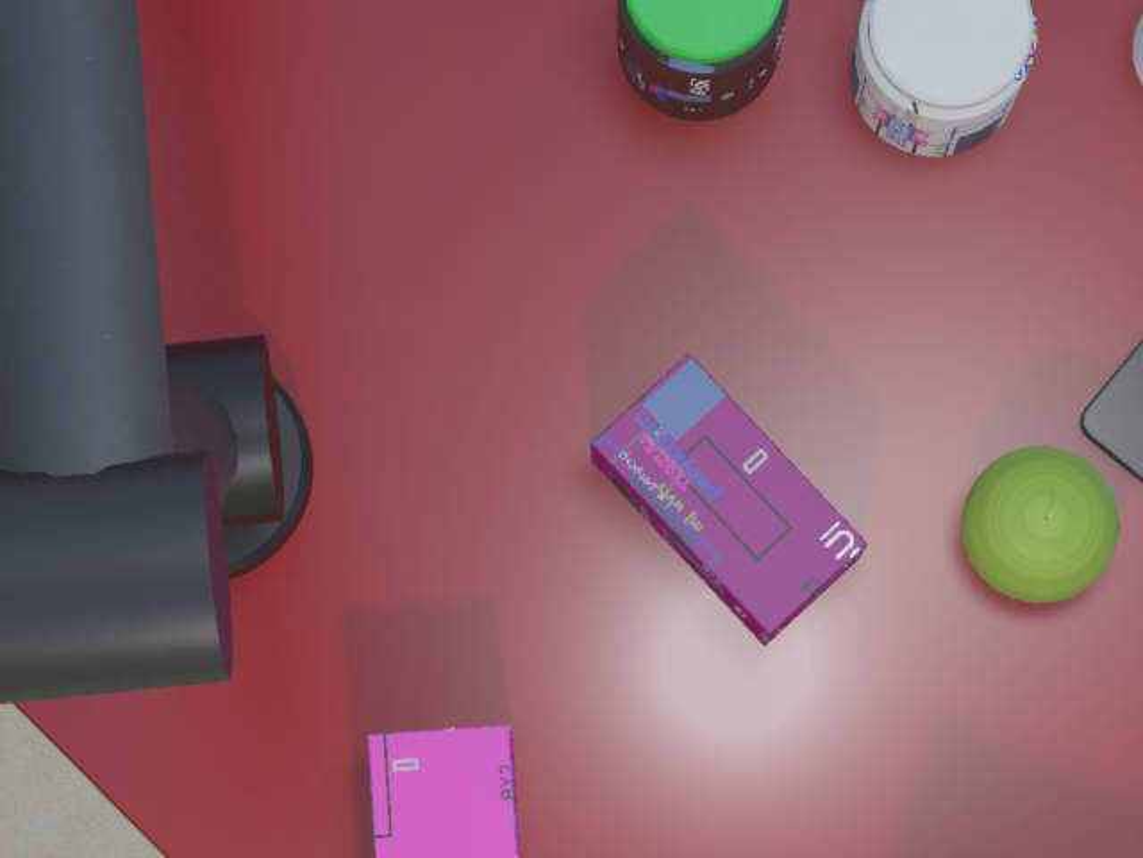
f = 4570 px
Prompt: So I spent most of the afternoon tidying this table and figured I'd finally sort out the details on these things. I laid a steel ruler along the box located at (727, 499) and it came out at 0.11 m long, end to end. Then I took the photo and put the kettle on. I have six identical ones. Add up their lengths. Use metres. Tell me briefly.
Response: That comes to 0.66 m.

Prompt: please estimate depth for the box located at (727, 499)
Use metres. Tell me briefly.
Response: The camera is 1.9 m from the box located at (727, 499).

